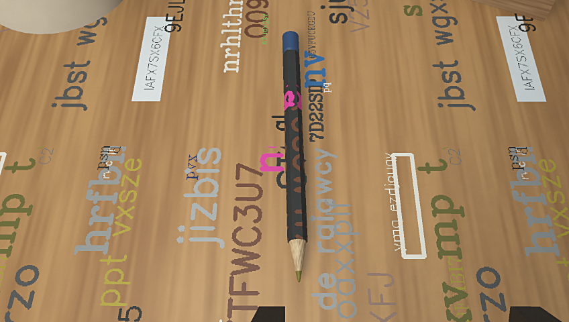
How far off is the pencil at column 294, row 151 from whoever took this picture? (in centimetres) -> about 22.7 cm
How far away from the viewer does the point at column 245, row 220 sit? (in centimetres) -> about 21.9 cm
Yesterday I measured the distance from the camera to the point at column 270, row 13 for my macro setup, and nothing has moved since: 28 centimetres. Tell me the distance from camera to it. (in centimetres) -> 28 cm
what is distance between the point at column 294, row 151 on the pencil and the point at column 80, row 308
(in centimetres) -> about 10 cm
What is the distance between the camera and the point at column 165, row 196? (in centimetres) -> about 22.8 cm
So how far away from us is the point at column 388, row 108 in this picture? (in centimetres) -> about 24.9 cm
